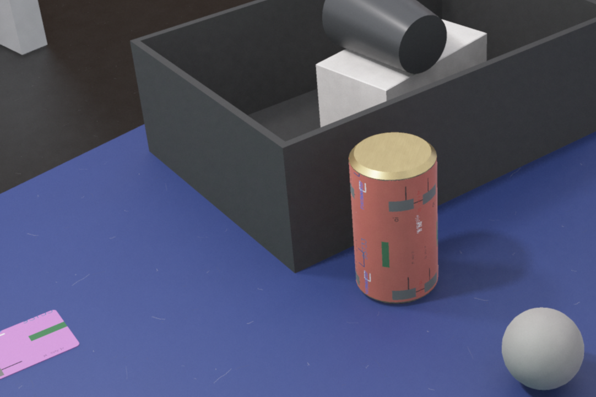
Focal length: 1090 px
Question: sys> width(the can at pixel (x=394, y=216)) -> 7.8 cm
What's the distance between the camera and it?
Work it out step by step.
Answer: True size = 7.8 cm (from the question)
Opposite edges: (352, 219), (436, 217)
Size in pixels = sqrt((436 - 352)**2 + (219 - 217)**2) = 84 px
Depth = focal length * true size / size in pixels = 1090 * 7.8 / 84 = 101.2 cm
